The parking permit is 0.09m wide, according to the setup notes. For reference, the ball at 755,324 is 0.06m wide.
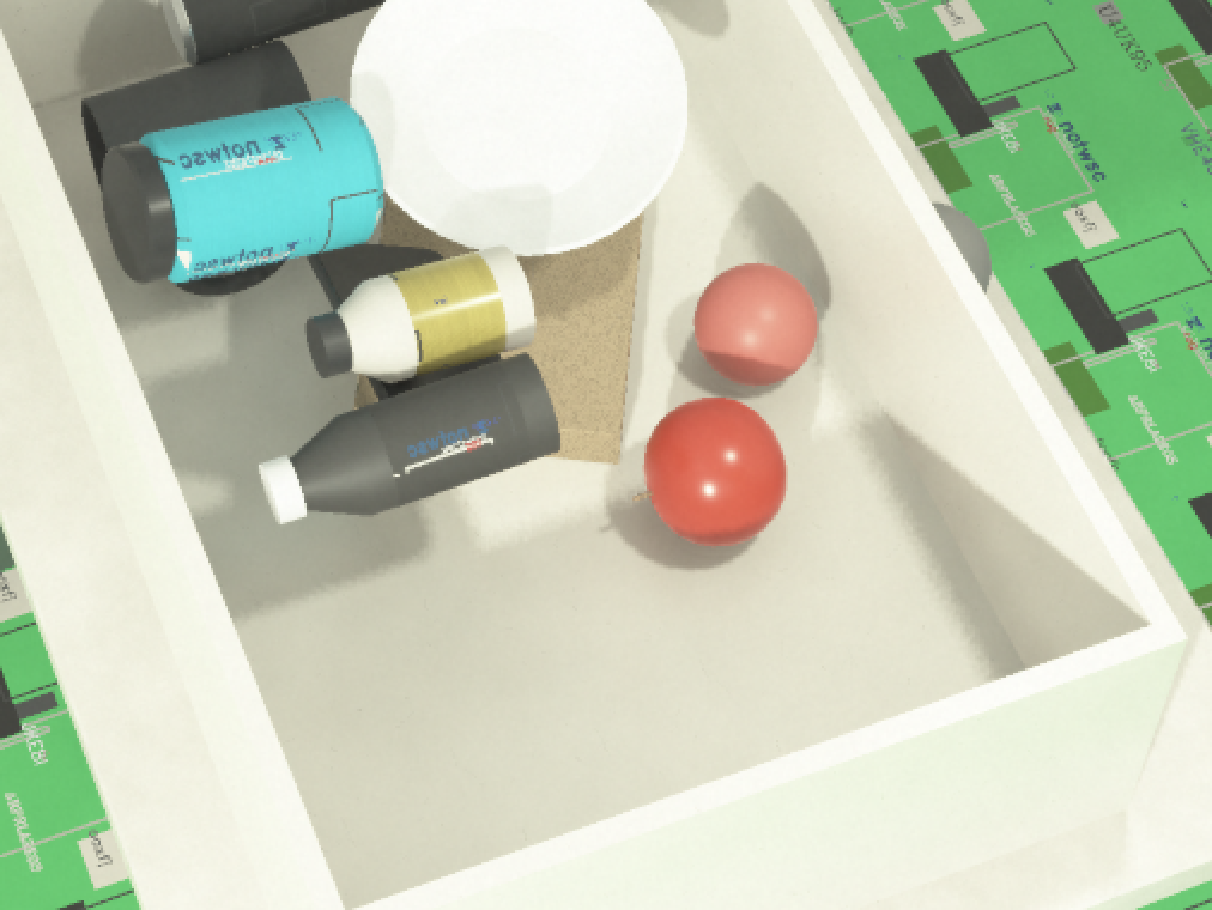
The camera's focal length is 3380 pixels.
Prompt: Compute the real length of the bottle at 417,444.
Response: 0.14m.

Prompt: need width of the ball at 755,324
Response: 0.06m.

